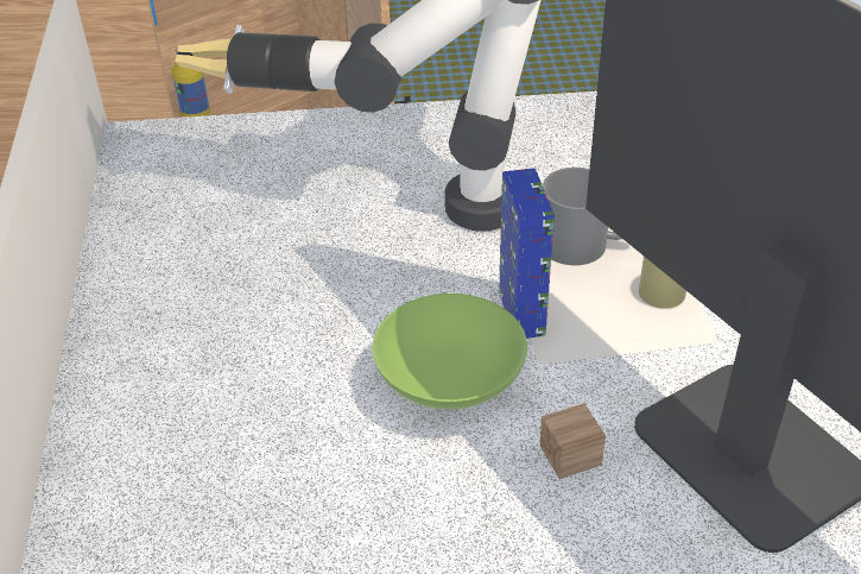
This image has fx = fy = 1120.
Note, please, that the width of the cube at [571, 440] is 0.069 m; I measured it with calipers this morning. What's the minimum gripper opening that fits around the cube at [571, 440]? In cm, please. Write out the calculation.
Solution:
True size ≈ 6.9 cm (given)
Answer: 6.9 cm
